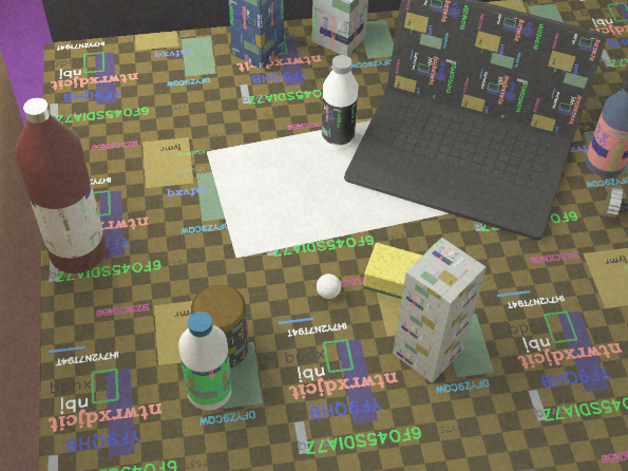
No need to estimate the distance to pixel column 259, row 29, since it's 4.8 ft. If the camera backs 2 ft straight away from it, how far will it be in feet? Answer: That comes to 6.8 ft.
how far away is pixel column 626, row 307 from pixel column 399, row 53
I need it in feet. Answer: A string stretched from pixel column 399, row 53 to pixel column 626, row 307 would measure 1.6 ft.
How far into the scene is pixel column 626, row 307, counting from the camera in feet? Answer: The scene depth at pixel column 626, row 307 is 4.2 ft.
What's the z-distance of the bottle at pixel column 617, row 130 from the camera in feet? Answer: The z-distance from the camera to the bottle at pixel column 617, row 130 is 4.4 ft.
